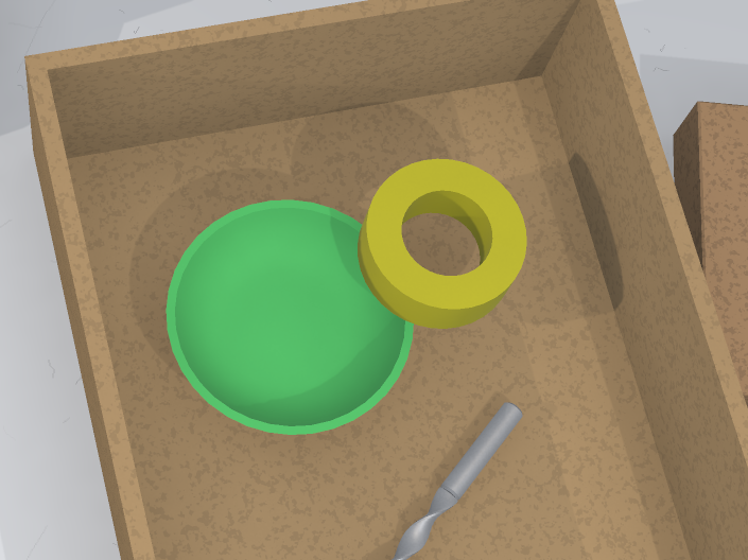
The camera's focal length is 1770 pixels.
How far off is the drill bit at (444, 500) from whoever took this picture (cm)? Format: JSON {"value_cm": 61}
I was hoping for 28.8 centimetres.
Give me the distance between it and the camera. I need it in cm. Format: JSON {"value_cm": 61}
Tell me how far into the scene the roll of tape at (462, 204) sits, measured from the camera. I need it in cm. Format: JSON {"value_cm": 61.9}
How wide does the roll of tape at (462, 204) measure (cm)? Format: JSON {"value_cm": 5.5}
